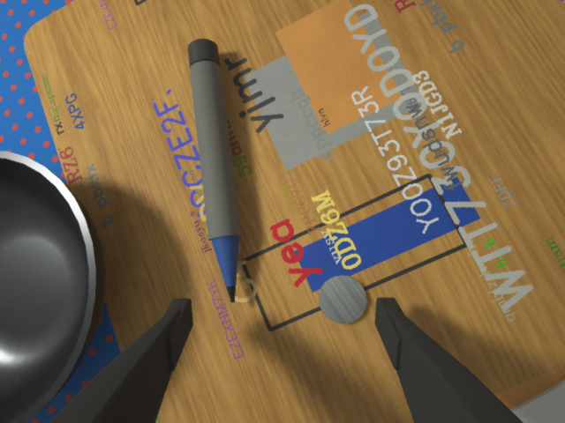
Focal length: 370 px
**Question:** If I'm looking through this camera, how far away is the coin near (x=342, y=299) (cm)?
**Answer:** 14.9 cm

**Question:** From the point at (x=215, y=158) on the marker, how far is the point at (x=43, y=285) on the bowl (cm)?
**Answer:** 10.4 cm

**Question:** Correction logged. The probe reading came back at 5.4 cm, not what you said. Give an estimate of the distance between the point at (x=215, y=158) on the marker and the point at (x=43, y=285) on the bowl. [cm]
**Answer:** 5.4 cm

